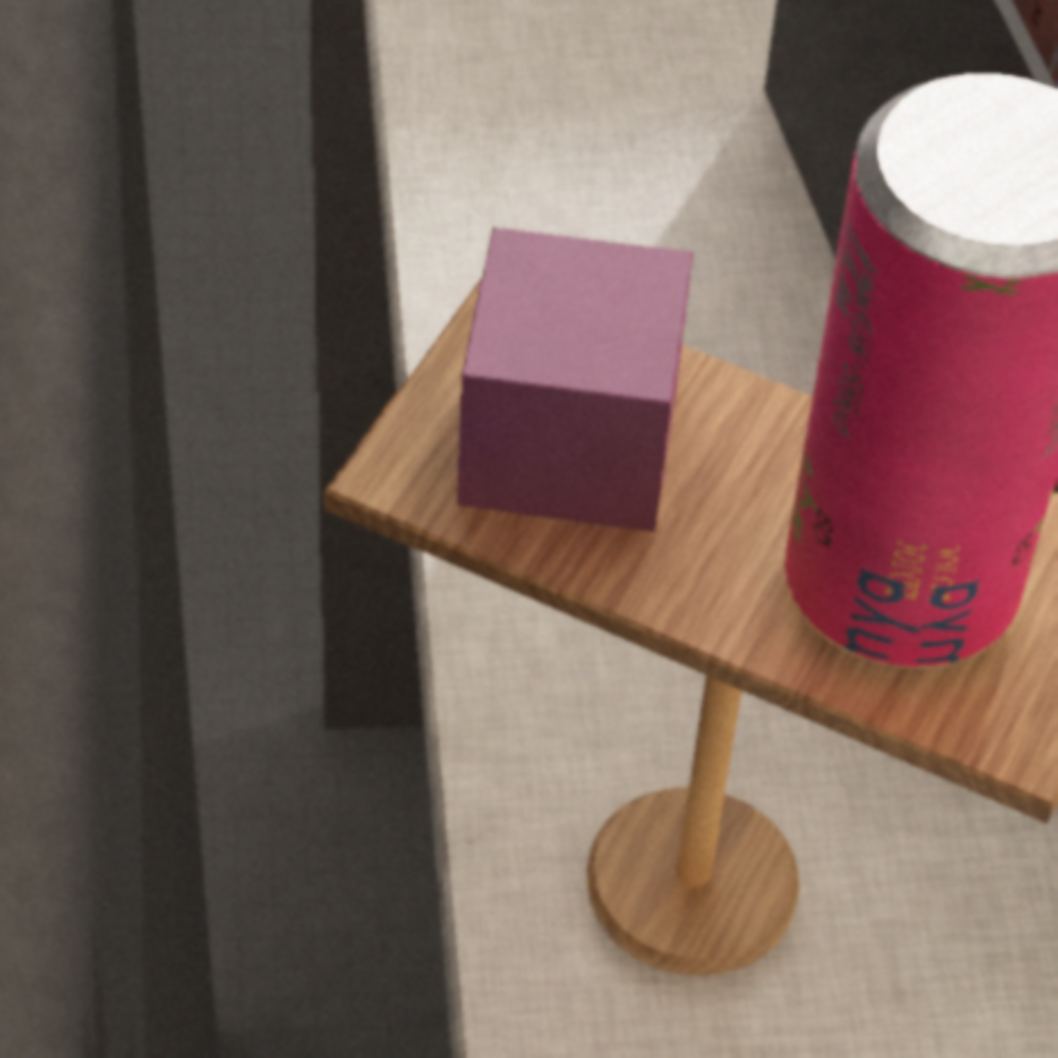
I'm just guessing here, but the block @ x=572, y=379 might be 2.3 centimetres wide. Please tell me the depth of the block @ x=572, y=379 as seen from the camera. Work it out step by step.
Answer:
Physical span ≈ 4.6 cm
Endpoints: (465, 363), (674, 392)
Span in the image = √((674 − 465)² + (392 − 363)²) = 211 px
Focal length ≈ 3020 px
Depth = focal length × physical span ÷ span in the image = 3020 × 4.6 ÷ 211 = 65.8 cm
